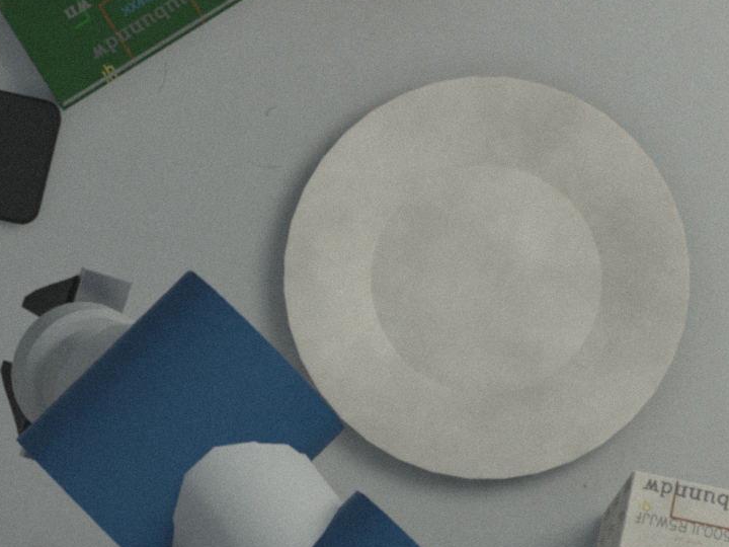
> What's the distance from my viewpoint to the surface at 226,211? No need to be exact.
202 cm
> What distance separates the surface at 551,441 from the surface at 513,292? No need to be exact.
9 cm
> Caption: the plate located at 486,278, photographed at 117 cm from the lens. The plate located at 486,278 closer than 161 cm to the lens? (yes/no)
yes
